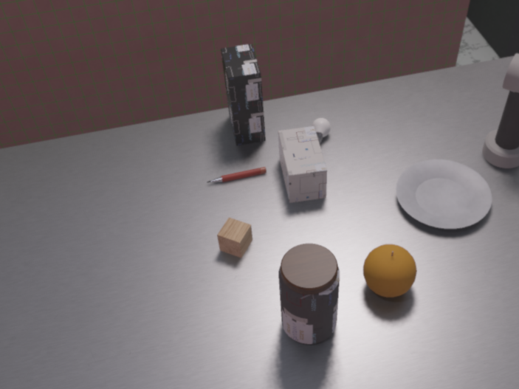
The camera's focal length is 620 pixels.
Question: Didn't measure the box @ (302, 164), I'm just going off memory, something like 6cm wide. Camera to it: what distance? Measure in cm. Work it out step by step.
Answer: Real span ≈ 7.4 cm
Edges: (282, 168), (323, 159)
Span in the image = √((323 - 282)² + (168 - 159)²) = 42 px
Depth = focal length · real span / span in the image = 620 · 7.4 / 42 = 109.2 cm
